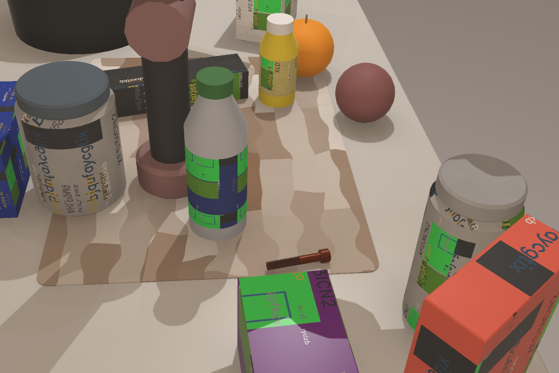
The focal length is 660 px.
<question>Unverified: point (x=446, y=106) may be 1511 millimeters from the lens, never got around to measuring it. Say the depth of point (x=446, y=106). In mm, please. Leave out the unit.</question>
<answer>2414</answer>
